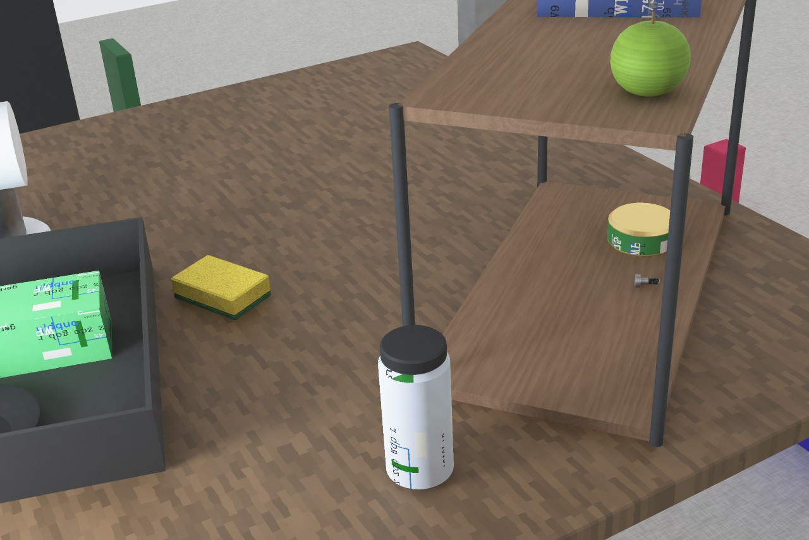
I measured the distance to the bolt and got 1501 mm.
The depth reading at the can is 1569 mm.
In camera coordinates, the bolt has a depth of 1501 mm.
